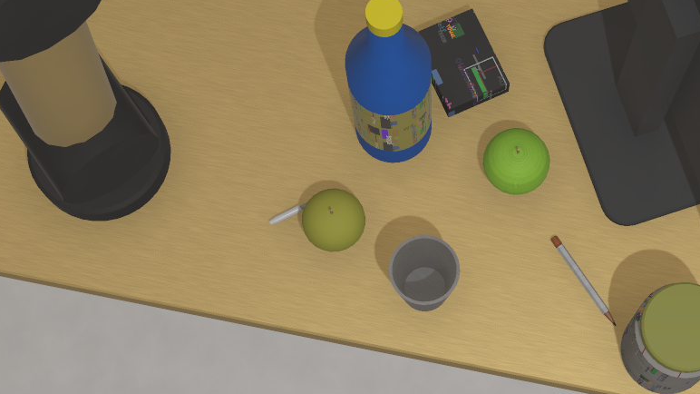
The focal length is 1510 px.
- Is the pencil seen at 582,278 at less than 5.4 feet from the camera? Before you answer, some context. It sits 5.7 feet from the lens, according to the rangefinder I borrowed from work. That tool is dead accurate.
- No.
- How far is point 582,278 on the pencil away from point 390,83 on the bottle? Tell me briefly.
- I get 1.2 feet.
